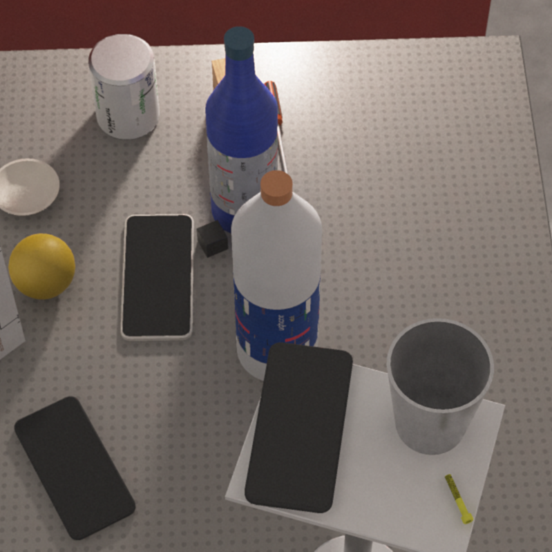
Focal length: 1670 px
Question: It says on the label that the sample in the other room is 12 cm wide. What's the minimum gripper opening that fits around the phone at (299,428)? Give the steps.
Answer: Depth ≈ 140.1 cm
Edges: (256, 421), (342, 433)
Size in pixels = √((342 - 256)² + (433 - 421)²) = 87 px
Real size = depth · size in pixels / focal length = 140.1 · 87 / 1670 = 7.3 cm
